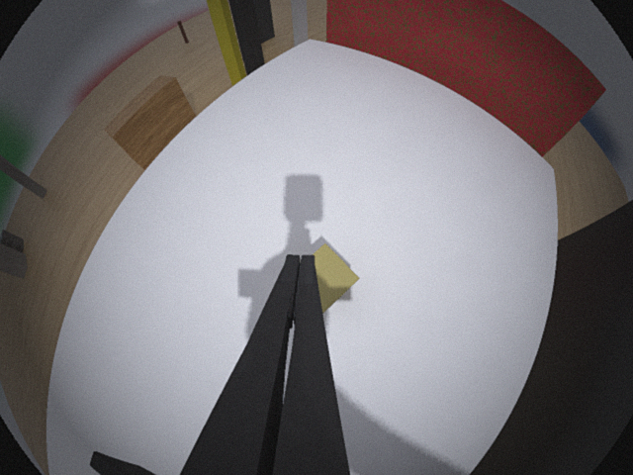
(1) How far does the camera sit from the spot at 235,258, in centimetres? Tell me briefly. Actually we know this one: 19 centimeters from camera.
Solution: 19 centimetres from the camera.
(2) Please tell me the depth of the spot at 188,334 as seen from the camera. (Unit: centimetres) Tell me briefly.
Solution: 16.7 centimetres from the camera.
